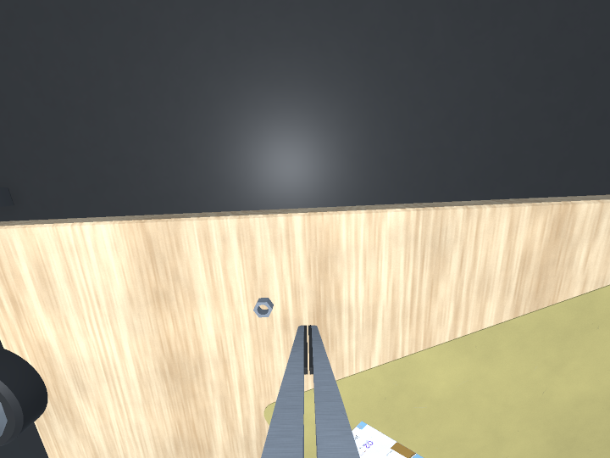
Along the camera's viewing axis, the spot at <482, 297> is 17 centimetres out.
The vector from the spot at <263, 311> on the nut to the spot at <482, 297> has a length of 16.9 centimetres.
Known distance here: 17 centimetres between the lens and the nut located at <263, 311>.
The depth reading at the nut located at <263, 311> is 17 centimetres.
